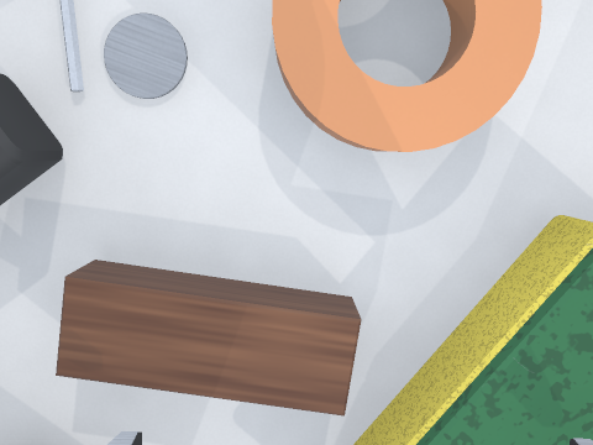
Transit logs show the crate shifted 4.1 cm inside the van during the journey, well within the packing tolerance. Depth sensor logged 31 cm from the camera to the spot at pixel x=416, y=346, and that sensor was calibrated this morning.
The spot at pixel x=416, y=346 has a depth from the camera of 31 cm.
